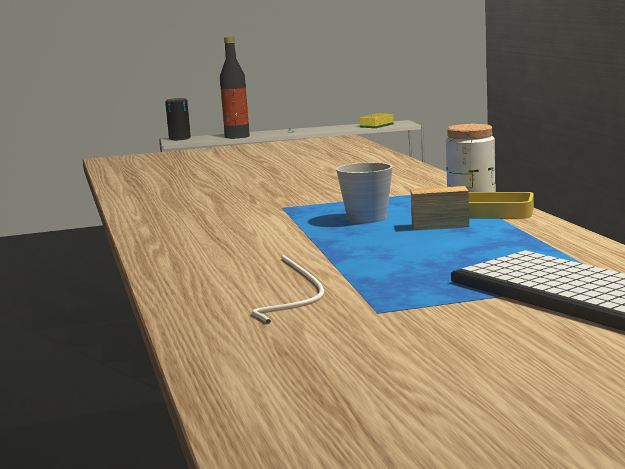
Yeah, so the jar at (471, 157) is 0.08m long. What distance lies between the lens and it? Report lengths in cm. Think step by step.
Real size ≈ 8.0 cm (your figure)
Edge pixels: (469, 124), (471, 191)
Size in the image = √((471 − 469)² + (191 − 124)²) = 67 px
Focal length ≈ 1010 px
Distance from the camera = focal length × real size ÷ size in the image = 1010 × 8.0 ÷ 67 = 120.6 cm
